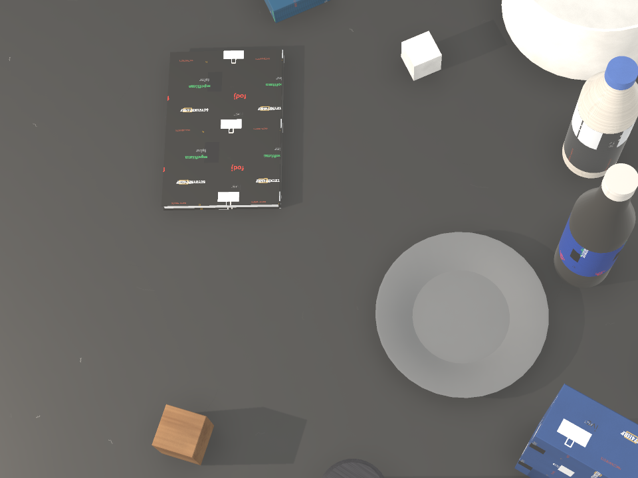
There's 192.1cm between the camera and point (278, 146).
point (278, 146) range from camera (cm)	192.1
